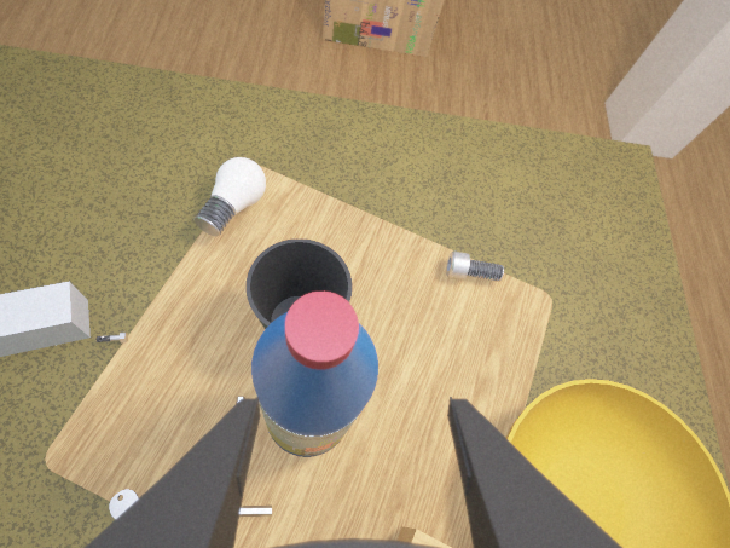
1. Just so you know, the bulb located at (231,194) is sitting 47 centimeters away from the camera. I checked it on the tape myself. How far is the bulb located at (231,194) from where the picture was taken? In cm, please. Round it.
47 centimeters
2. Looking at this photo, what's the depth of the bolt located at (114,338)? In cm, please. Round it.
43 centimeters
